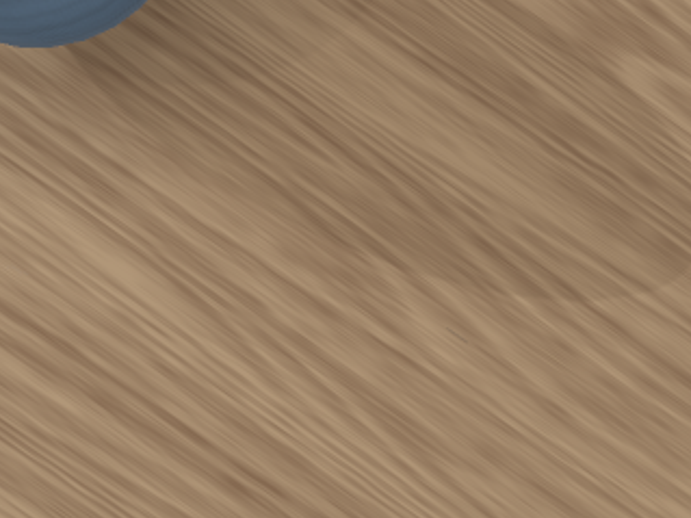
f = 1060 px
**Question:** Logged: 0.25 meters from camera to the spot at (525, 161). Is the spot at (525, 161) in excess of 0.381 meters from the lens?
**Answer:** No

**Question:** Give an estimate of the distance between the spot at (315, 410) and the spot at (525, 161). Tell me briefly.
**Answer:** Taking depth into account, the spot at (315, 410) and the spot at (525, 161) are 0.077 meters apart.

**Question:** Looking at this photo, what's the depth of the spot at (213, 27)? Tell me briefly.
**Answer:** The spot at (213, 27) has a depth from the camera of 0.261 meters.

